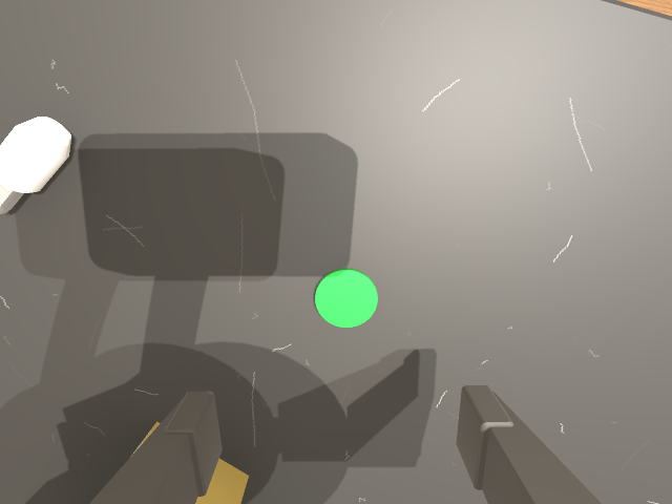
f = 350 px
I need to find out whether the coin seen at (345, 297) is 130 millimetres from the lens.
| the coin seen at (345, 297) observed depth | 117 millimetres |
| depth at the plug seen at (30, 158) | 97 millimetres |
